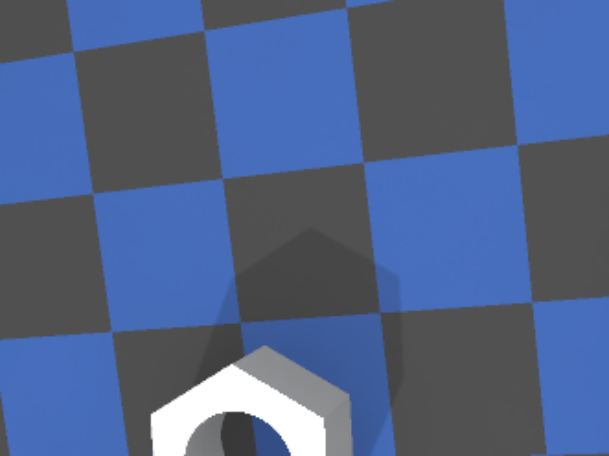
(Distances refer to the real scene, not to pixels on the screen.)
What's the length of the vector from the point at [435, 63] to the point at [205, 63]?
0.034m
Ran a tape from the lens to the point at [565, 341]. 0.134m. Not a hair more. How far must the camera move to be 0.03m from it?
0.104m
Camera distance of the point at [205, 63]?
0.147m
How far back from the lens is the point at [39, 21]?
0.155m
